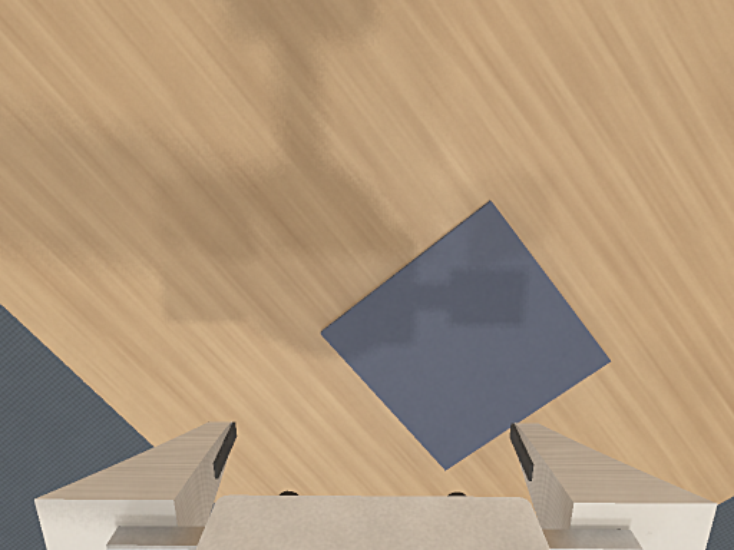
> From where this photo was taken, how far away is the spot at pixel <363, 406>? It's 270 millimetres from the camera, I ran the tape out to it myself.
270 millimetres.
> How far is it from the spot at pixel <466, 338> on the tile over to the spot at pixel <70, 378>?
Straight line: 1422 millimetres.
